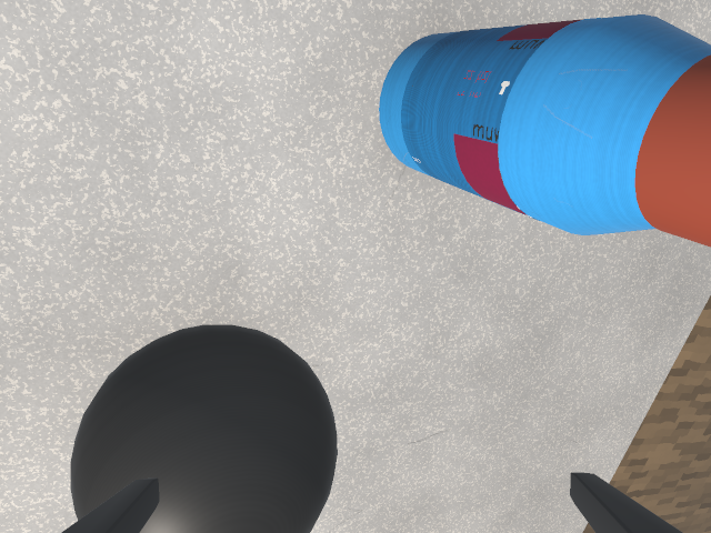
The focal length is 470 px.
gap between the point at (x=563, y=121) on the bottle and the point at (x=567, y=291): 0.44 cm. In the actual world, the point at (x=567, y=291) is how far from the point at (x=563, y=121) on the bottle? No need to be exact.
0.44 cm can't be right. It looks like about 14 cm.
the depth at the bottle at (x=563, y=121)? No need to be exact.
8 cm
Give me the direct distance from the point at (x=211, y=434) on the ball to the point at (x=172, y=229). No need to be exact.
6 cm
